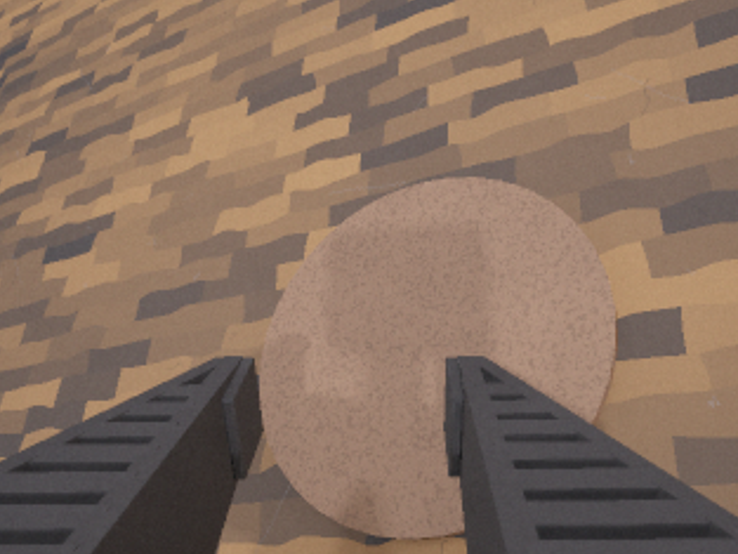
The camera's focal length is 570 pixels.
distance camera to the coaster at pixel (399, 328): 0.156 meters
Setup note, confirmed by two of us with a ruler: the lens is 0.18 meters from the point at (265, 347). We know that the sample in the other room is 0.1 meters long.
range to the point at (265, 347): 0.18 meters
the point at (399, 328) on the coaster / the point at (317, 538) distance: 0.06 meters
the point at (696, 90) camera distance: 0.154 meters
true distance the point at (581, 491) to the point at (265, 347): 0.131 meters
